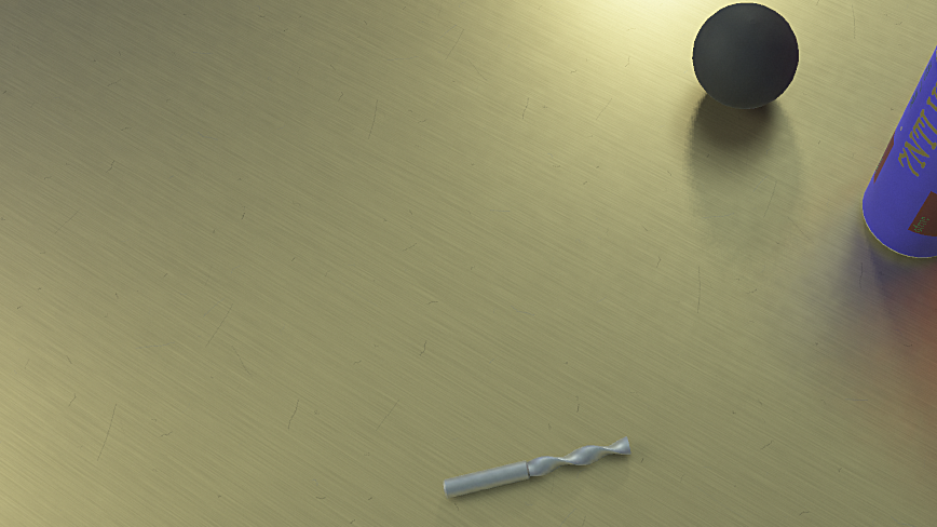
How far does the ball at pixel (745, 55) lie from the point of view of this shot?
50.6 centimeters
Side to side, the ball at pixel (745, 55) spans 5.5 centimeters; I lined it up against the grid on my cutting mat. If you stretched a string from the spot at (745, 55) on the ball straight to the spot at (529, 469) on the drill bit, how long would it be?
22.9 centimeters
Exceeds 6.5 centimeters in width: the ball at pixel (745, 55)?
no
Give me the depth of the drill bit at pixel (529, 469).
44.3 centimeters
